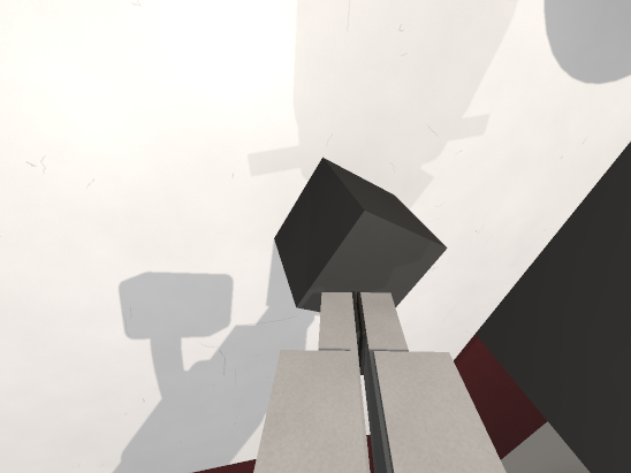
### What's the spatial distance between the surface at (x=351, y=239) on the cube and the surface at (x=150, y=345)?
6.1 inches.

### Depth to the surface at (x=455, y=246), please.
9.2 inches.

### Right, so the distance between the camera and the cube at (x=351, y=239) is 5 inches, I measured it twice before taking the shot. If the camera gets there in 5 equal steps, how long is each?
1 inch.

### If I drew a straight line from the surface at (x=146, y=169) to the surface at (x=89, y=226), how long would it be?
1.5 inches.

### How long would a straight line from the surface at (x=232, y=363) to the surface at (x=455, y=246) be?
7.3 inches.

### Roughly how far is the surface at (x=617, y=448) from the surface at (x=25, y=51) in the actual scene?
28.1 inches.

